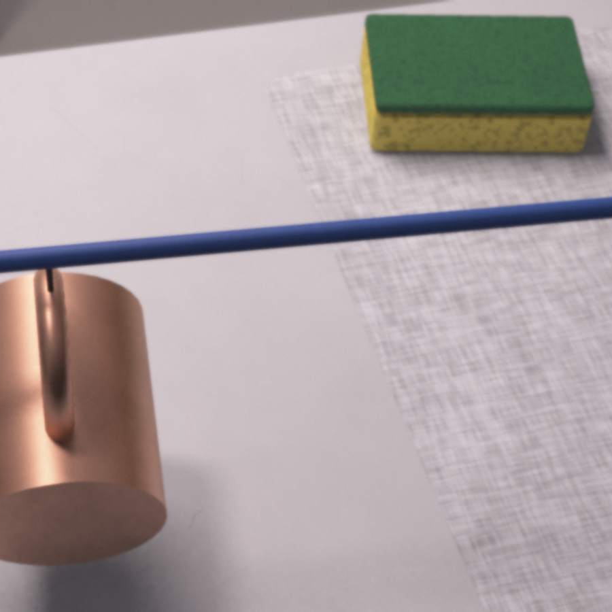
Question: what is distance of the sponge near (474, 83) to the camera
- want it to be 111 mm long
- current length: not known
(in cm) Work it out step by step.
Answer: Real size ≈ 11.0 cm
Edges: (361, 81), (589, 83)
Size in the image = √((589 − 361)² + (83 − 81)²) = 228 px
Focal length ≈ 1600 px
Depth = focal length × real size ÷ size in the image = 1600 × 11.0 ÷ 228 = 77.2 cm
